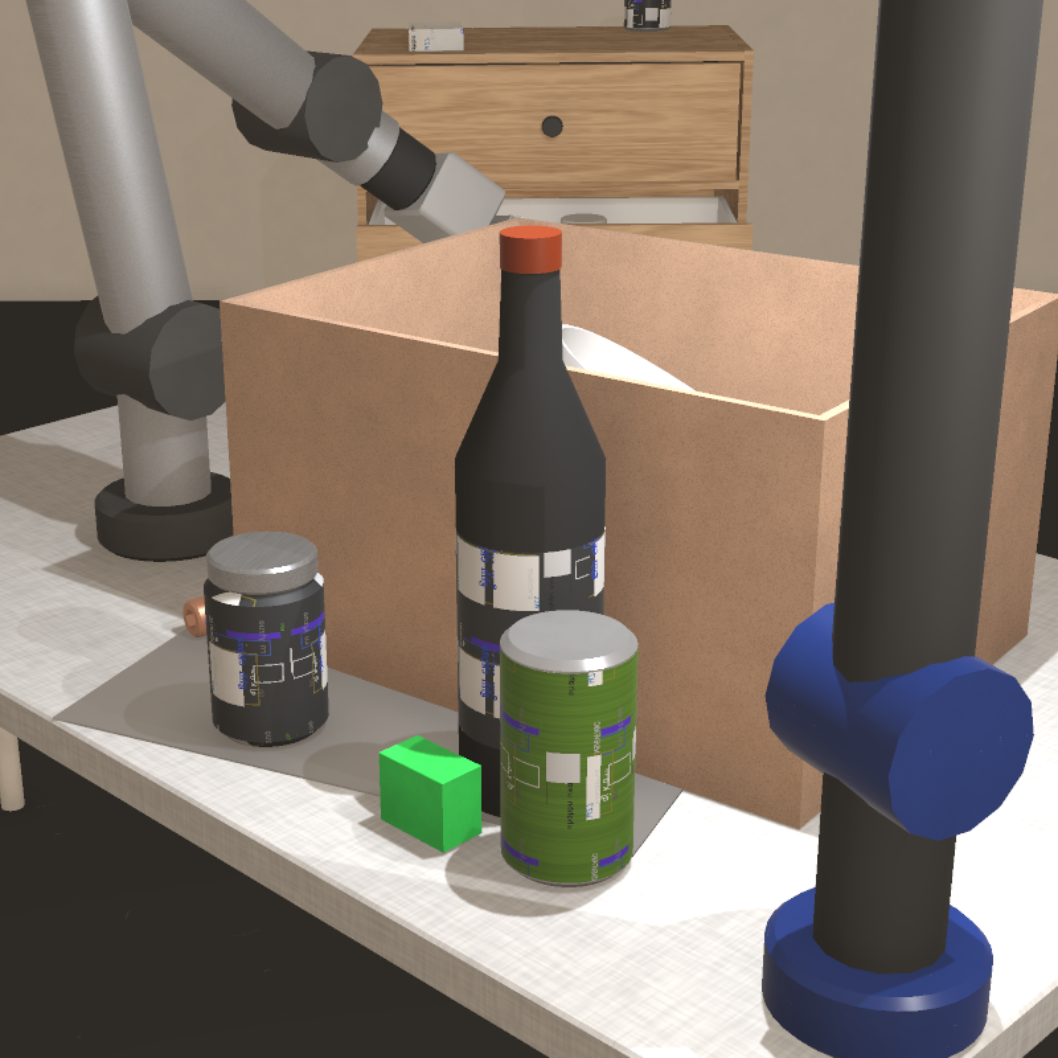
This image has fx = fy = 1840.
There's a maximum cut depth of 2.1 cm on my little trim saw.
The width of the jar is 6.4 cm.
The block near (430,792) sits 92.1 cm from the camera.
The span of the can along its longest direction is 13.4 cm.
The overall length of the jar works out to 12 cm.
